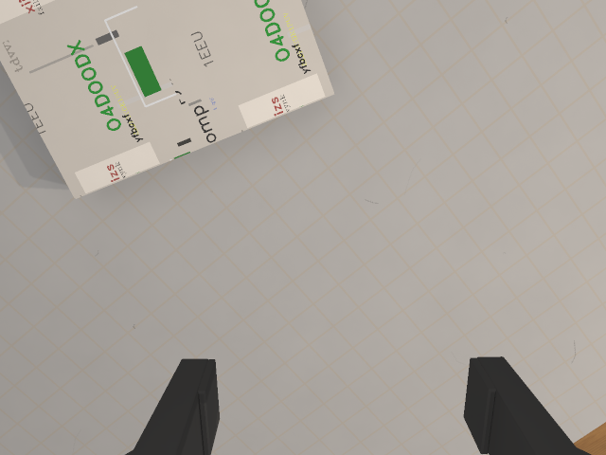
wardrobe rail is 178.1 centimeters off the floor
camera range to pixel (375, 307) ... 42.1 centimeters
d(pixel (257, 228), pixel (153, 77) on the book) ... 14.1 centimeters
